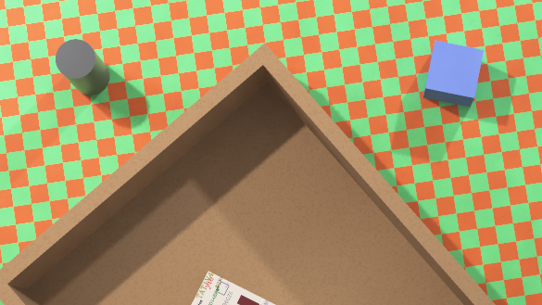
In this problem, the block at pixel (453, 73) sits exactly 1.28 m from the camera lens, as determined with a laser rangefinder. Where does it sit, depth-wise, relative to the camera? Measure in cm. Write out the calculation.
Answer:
Distance from the camera = 128.0 cm, as given
No estimate is needed, so the answer is 128.0 cm.
